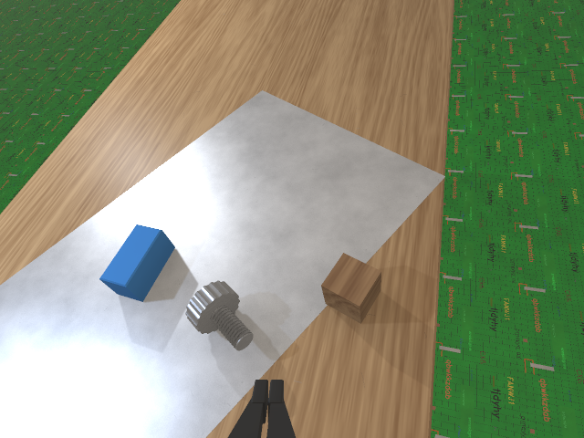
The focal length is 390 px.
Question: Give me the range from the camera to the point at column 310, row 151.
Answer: 0.5 meters

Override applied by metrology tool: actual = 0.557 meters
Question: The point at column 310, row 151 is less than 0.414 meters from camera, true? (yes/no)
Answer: no

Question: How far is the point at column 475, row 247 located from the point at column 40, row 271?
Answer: 1.412 meters

